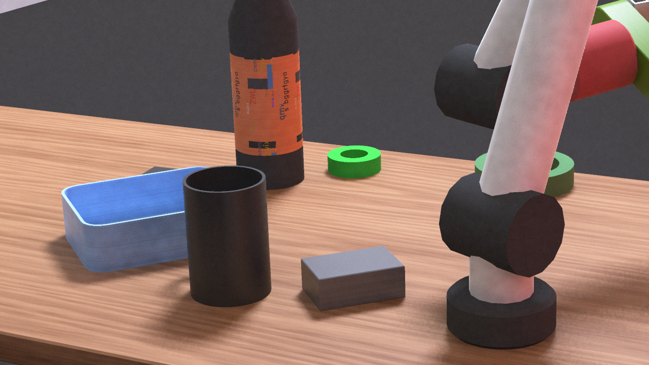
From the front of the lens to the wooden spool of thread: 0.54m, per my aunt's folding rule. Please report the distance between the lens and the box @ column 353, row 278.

Along the camera's viewing axis, the box @ column 353, row 278 is 1.304m out.

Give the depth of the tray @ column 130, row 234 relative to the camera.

The distance between the lens and the tray @ column 130, row 234 is 1.407m.

